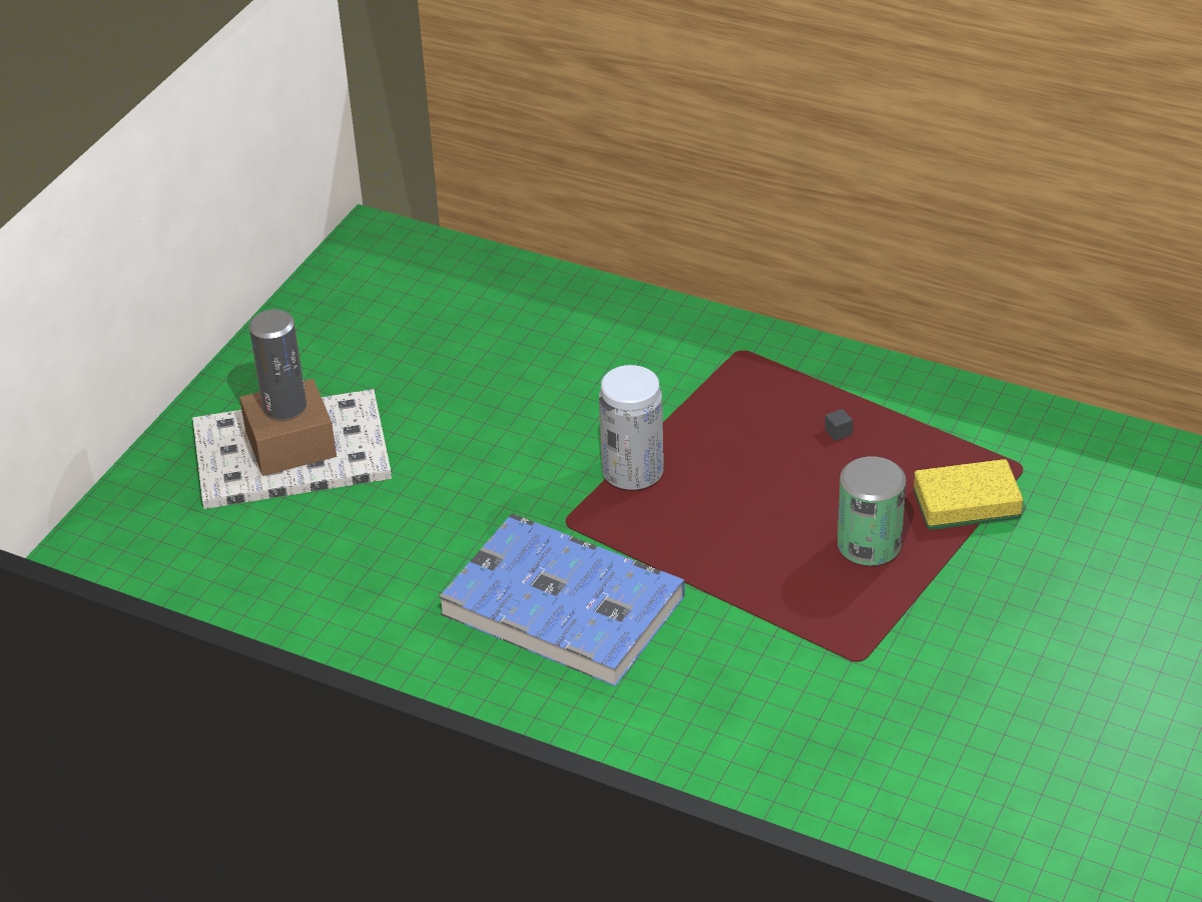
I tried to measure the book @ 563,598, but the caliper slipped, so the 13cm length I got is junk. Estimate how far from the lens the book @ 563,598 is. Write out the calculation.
True span ≈ 23.5 cm
Opposite edges: (471, 559), (654, 635)
Span in pixels = √((654 − 471)² + (635 − 559)²) = 198 px
Focal length ≈ 2380 px
Distance = focal length × true span / span in pixels = 2380 × 23.5 / 198 = 282.5 cm
